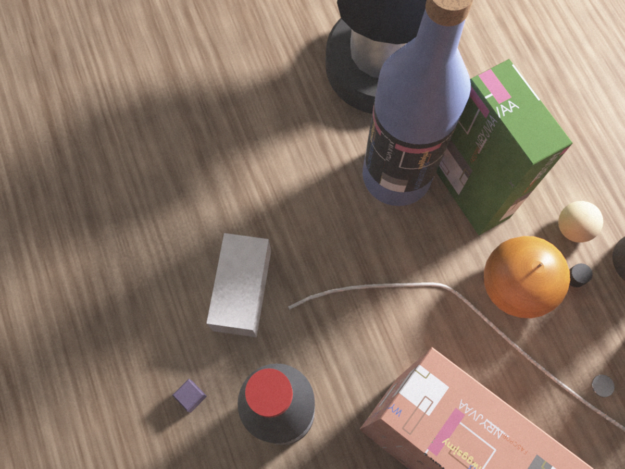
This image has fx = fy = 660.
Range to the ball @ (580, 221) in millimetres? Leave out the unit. 665
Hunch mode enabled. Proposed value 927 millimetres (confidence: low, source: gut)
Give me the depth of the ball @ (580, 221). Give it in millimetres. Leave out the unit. 665
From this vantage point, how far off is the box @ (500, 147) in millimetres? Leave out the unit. 565
